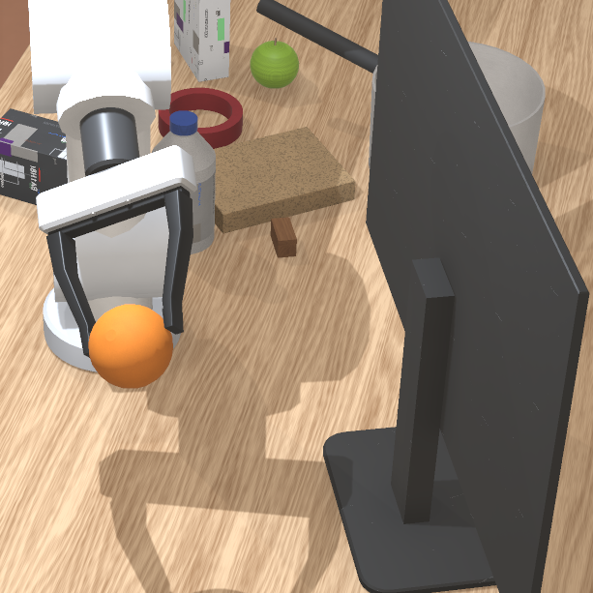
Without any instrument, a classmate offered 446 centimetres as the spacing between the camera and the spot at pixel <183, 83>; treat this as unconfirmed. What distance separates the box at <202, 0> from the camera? 243 centimetres, roughly.
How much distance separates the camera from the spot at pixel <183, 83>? About 250 centimetres from the camera.
